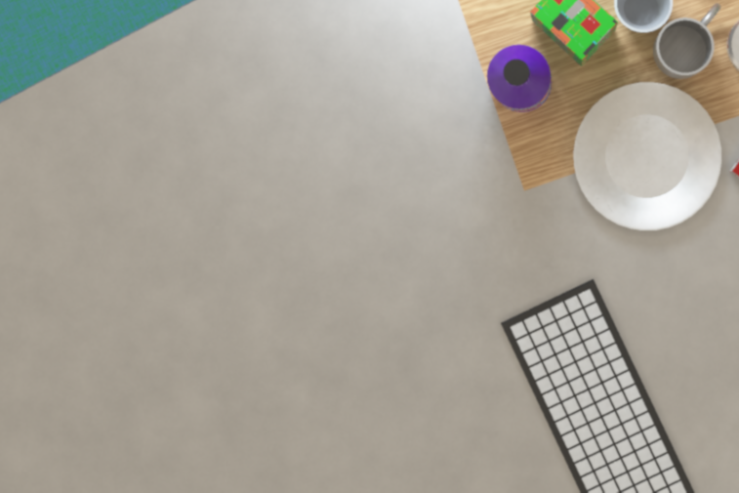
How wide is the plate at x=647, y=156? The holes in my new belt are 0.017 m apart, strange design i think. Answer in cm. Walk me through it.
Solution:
Distance ≈ 276.6 cm
Edge pixels: (574, 156), (720, 156)
Apparent size = 720 − 574 = 146 px
Focal length ≈ 2190 px
True size = distance × apparent size ÷ focal length = 276.6 × 146 ÷ 2190 = 18.4 cm
